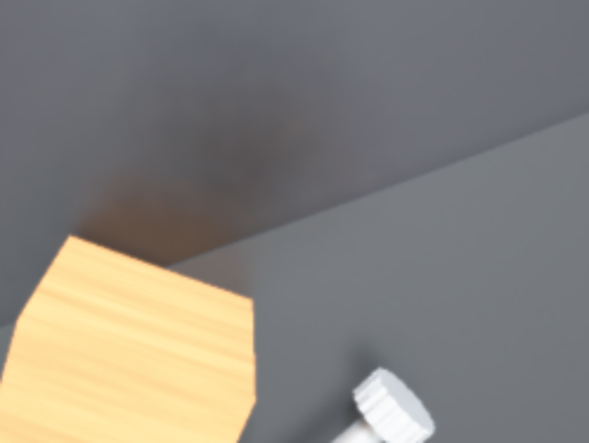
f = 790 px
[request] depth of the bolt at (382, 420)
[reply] The depth is 8.1 in.
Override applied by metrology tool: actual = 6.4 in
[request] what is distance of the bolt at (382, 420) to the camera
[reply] The camera is 6.4 in from the bolt at (382, 420).
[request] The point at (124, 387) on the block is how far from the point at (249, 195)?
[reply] It comes to 2.1 in.
